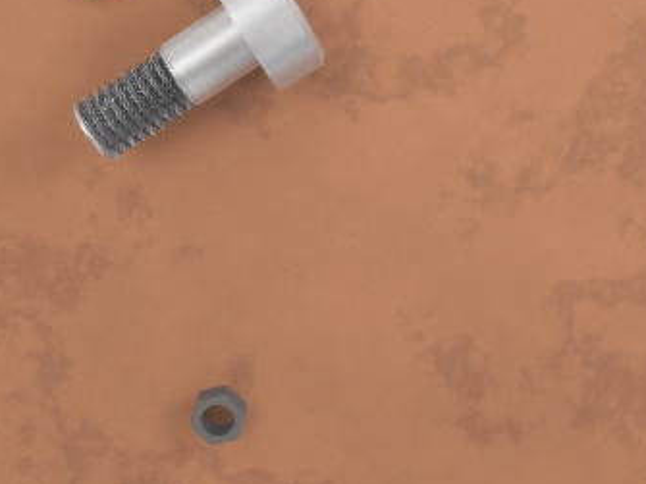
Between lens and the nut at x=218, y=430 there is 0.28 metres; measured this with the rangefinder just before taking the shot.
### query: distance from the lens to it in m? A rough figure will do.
0.28 metres.

